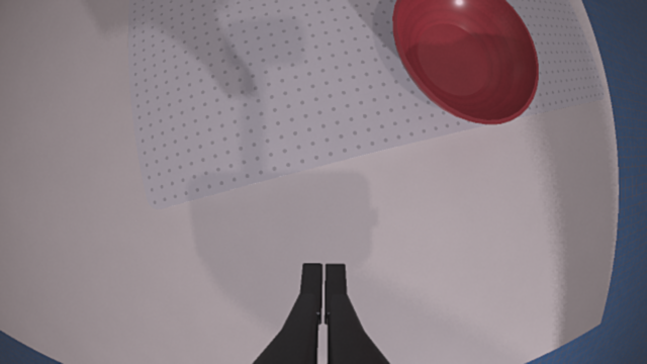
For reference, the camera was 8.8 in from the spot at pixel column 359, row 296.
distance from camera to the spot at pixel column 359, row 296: 8.8 in
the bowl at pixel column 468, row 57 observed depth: 8.4 in
